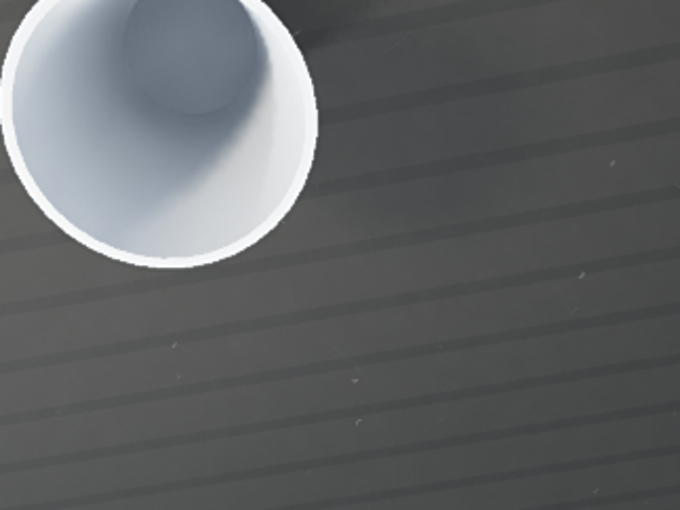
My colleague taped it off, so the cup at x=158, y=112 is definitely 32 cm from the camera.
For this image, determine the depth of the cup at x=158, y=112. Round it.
32 cm
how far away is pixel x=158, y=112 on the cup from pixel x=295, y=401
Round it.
About 18 cm
